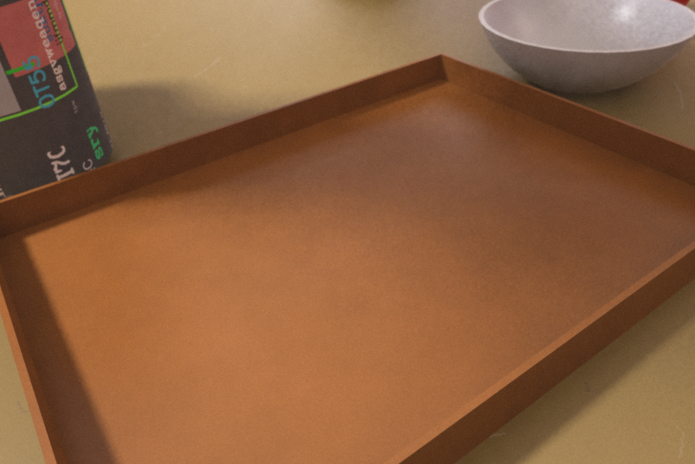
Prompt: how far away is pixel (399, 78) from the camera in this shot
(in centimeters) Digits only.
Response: 34.8

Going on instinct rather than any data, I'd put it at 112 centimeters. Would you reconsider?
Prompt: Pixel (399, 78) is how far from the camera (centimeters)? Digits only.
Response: 34.8

